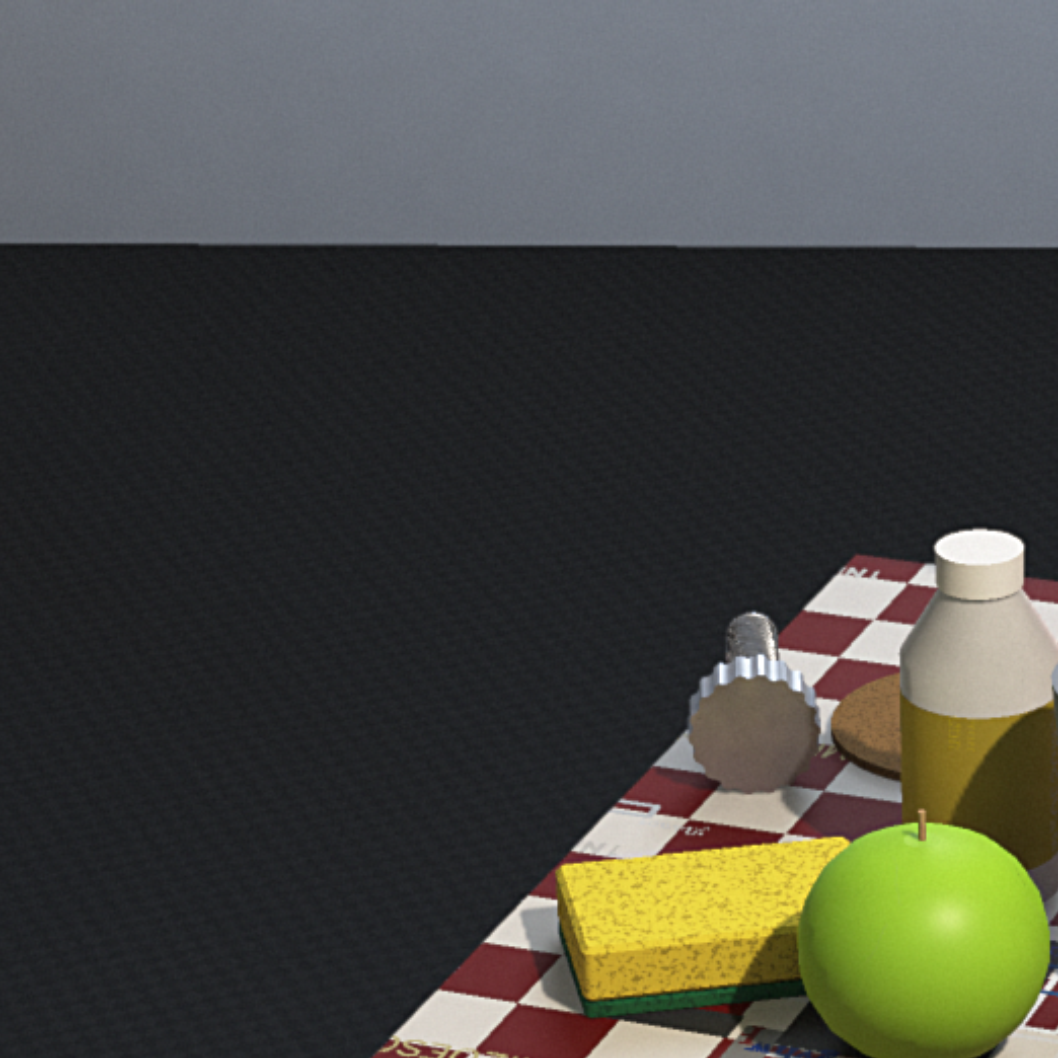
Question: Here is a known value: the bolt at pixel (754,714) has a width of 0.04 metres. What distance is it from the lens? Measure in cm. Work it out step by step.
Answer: Real span: about 4.0 cm (given)
Opposite edges: (690, 704), (815, 704)
Span in pixels = 815 - 690 = 125 px
Focal length: about 5410 px
Depth = focal length * real span / span in pixels = 5410 * 4.0 / 125 = 173.1 cm
